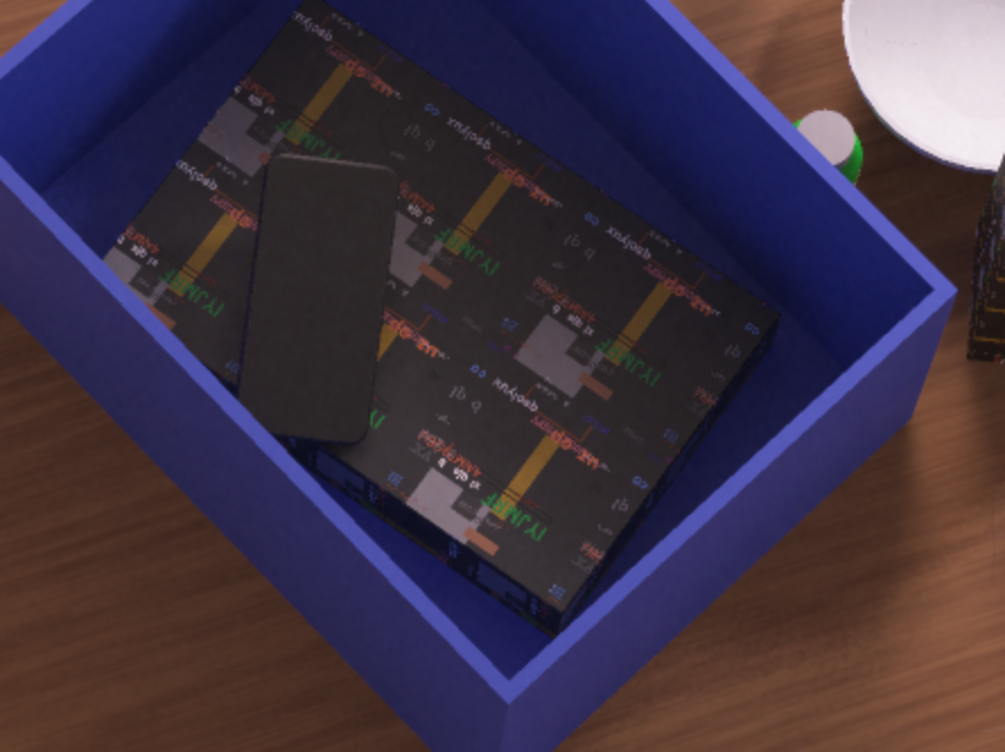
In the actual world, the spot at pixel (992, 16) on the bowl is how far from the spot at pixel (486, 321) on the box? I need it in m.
0.33 m
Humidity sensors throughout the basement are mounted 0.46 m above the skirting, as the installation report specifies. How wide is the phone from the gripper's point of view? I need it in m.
0.07 m
